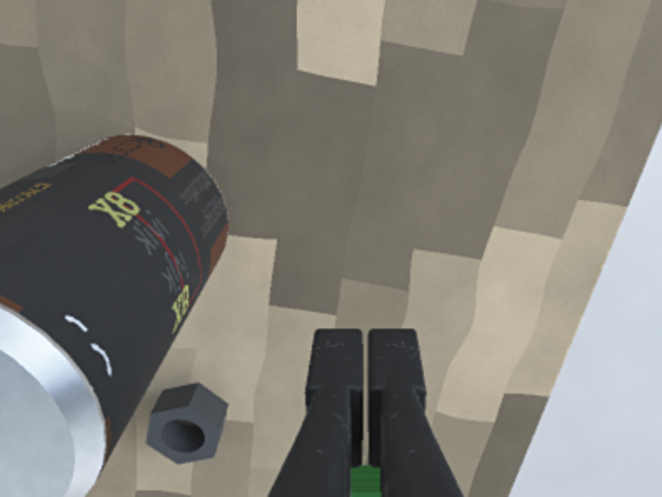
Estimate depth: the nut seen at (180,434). 25.4 centimetres
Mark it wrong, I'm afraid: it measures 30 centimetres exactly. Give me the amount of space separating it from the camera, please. 30 centimetres
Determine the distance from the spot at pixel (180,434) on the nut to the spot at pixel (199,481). 4.7 centimetres
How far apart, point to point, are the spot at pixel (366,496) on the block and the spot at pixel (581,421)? 123.5 centimetres
